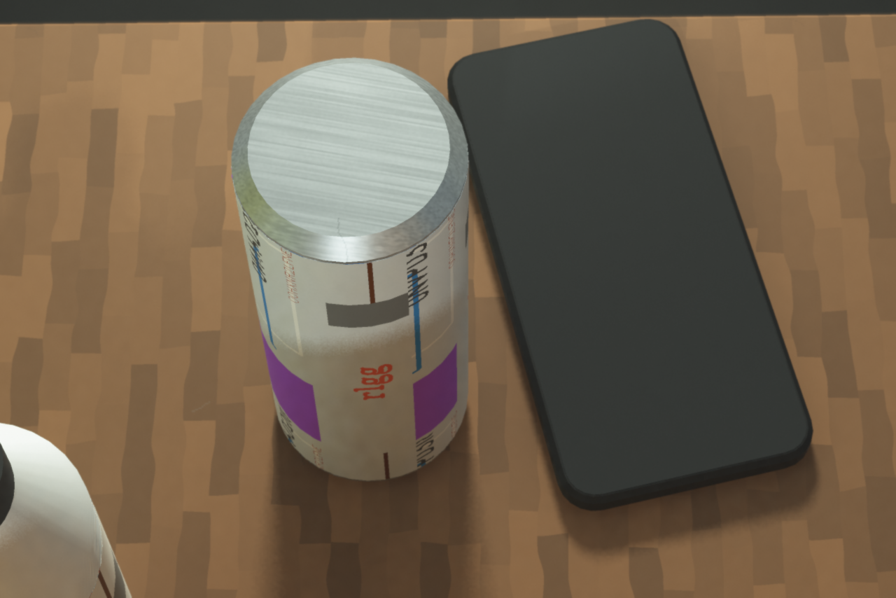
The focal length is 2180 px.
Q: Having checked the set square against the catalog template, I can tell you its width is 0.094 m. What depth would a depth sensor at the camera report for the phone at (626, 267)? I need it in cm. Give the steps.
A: True size: about 7.1 cm
Endpoints: (505, 296), (744, 228)
Size in the image = sqrt((744 - 505)^2 + (296 - 228)^2) = 248 px
Distance from the camera = focal length * true size / size in the image = 2180 * 7.1 / 248 = 62.4 cm
